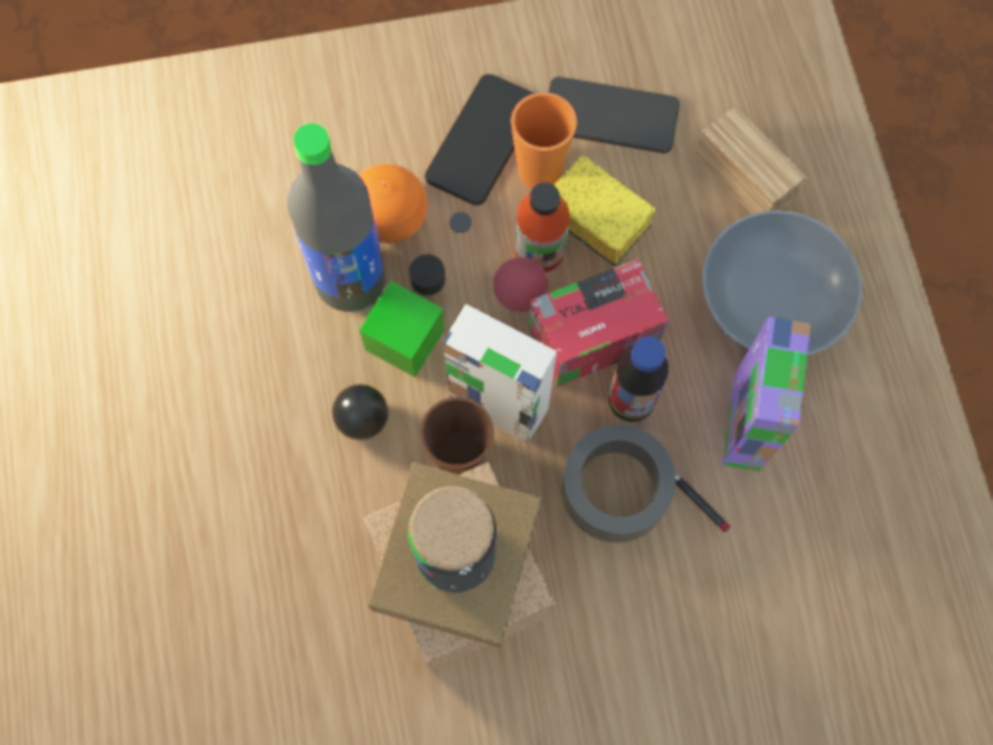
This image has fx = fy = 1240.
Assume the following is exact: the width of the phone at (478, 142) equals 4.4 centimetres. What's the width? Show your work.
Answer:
Physical size = 4.4 cm (your figure)
No estimate is needed, so the answer is 4.4 cm.
